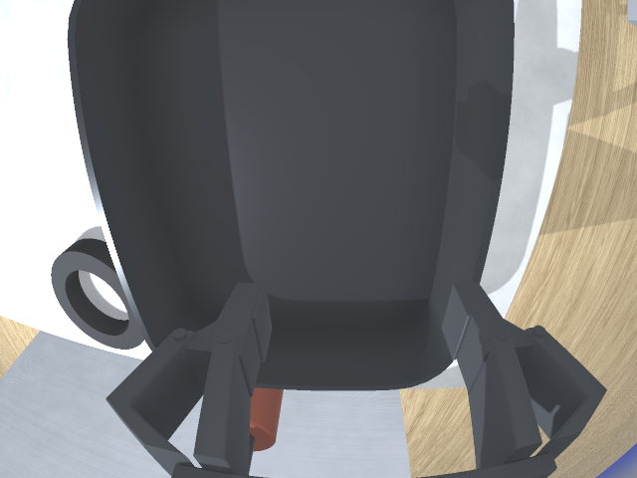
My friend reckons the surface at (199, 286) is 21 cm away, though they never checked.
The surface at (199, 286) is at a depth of 25.9 cm.
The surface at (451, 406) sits 156.6 cm from the camera.
